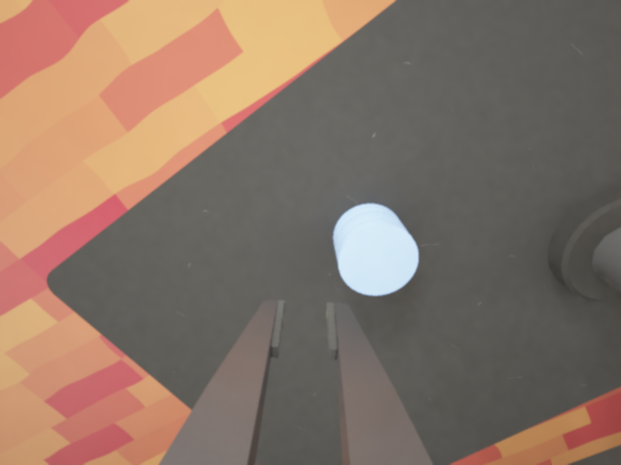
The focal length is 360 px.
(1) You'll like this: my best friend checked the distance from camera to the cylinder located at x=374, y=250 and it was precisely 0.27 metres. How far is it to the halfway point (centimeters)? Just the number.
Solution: 13.5
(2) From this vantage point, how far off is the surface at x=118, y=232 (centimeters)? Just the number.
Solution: 31
